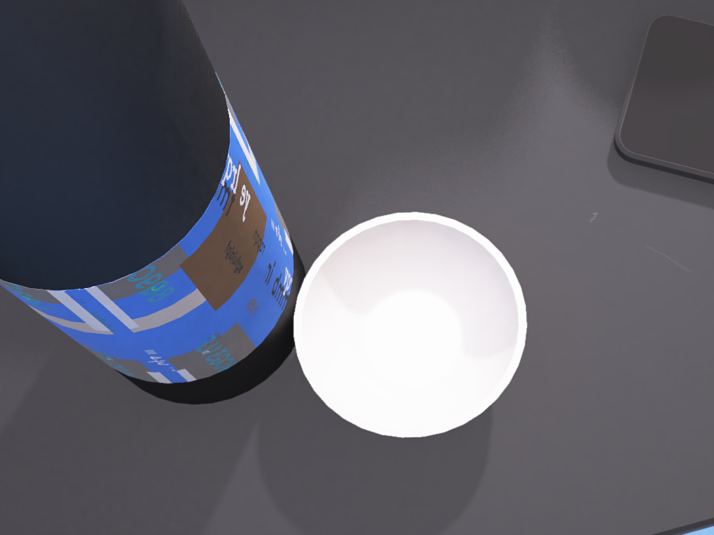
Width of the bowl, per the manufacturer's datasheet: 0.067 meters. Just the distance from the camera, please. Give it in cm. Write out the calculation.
Real size ≈ 6.7 cm, as given
Edges: (295, 311), (524, 338)
Size in pixels = √((524 − 295)² + (338 − 311)²) = 231 px
Focal length ≈ 1120 px
Depth = focal length × real size / size in pixels = 1120 × 6.7 / 231 = 32.5 cm
